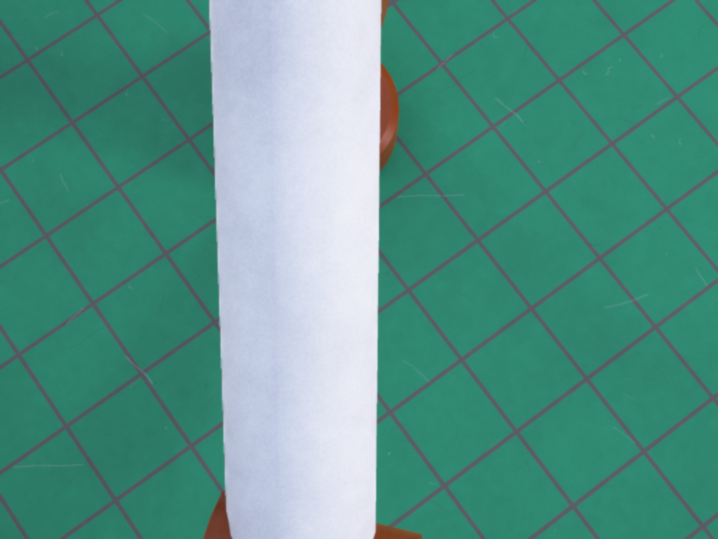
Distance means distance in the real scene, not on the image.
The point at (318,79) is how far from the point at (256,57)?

1.7 cm.

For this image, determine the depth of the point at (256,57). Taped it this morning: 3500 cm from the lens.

Roughly 29.9 cm. The 3500 cm figure must have the wrong number or unit.

